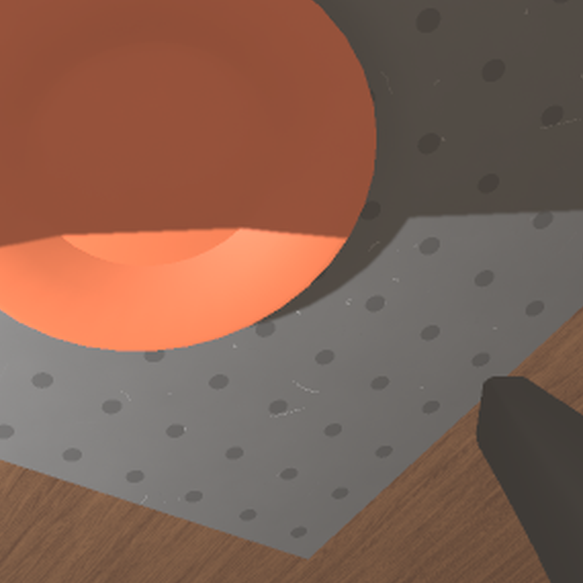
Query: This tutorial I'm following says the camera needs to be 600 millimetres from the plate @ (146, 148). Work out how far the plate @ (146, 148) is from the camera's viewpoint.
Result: 369 millimetres
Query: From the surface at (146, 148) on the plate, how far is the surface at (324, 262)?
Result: 102 millimetres
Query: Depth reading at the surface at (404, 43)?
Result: 373 millimetres
